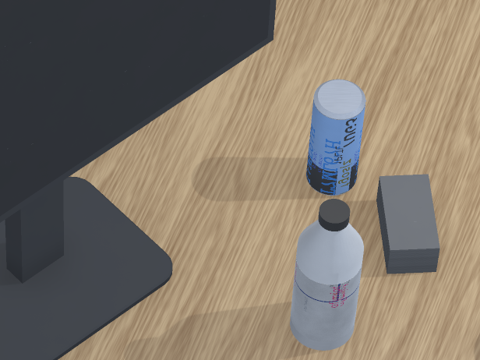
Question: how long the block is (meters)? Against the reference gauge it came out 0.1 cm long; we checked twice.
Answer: It looks closer to 0.1m, so I'd double-check that 0.1 cm.

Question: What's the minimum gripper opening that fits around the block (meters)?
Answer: 0.06m

